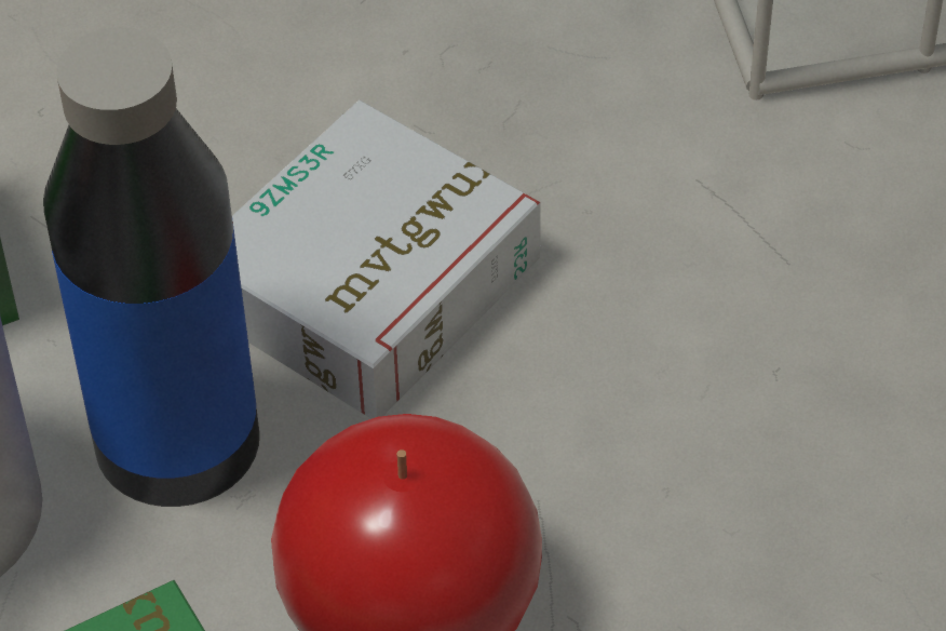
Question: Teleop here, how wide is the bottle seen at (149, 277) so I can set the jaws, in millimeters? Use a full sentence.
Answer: The width across the bottle seen at (149, 277) works out to 50 millimeters.

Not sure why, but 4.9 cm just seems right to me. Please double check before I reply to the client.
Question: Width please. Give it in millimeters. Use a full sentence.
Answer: In reality, the bottle seen at (149, 277) is 50 millimeters wide.

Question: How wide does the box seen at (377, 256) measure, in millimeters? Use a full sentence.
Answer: The span of the box seen at (377, 256) from edge to edge is 89 millimeters.

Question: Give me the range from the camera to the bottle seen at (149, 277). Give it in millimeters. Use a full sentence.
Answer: The bottle seen at (149, 277) is at a depth of 723 millimeters.

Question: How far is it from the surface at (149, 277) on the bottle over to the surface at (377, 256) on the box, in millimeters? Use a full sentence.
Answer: The straight-line distance between the surface at (149, 277) on the bottle and the surface at (377, 256) on the box is 122 millimeters.

